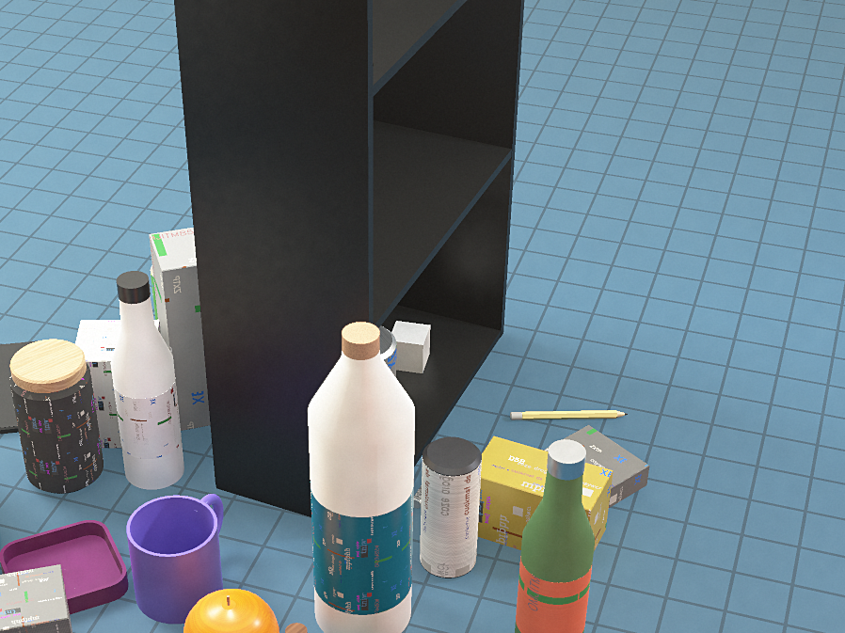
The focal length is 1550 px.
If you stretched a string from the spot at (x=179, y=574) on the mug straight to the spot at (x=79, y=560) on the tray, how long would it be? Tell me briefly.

~0.15 m

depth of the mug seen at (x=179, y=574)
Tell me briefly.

About 1.36 m from the camera.

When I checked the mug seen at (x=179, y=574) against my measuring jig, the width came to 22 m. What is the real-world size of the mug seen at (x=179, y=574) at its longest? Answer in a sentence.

That's around 0.12 m.

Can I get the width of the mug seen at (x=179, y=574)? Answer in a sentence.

22 m can't be right. It looks like about 0.08 m.

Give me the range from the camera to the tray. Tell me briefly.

1.46 m from the camera.

